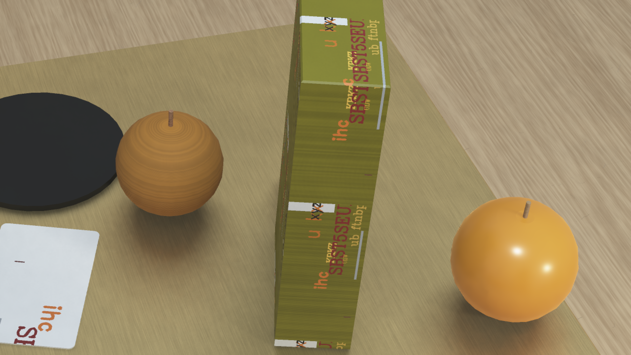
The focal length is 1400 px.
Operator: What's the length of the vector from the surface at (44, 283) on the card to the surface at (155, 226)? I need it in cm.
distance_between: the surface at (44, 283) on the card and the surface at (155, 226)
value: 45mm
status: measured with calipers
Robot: I get 4.5 centimeters.
